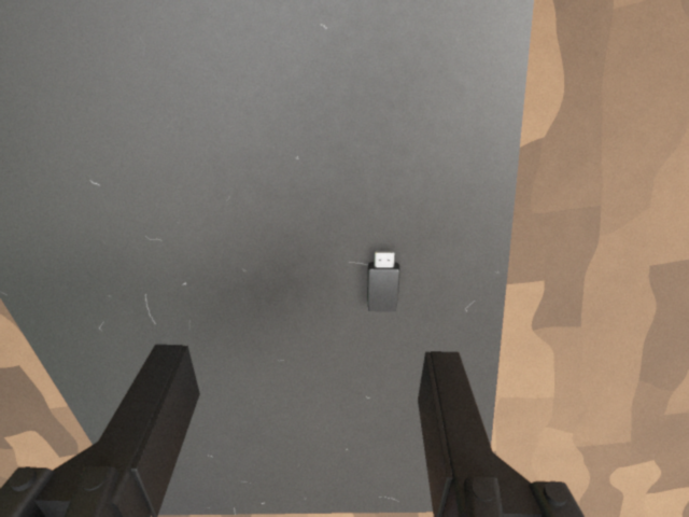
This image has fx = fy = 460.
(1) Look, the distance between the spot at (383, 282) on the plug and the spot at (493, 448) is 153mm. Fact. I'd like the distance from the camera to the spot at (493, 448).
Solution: 293mm
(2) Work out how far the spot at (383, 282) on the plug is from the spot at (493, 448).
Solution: 153mm
